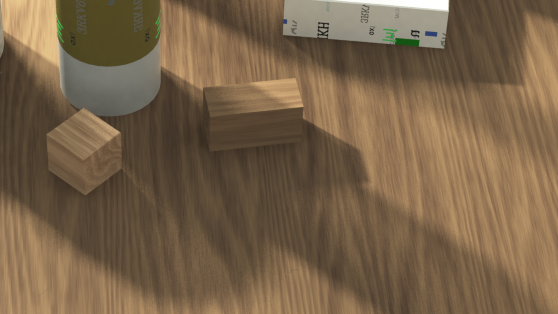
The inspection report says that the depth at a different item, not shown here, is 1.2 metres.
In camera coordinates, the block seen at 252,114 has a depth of 1.16 metres.
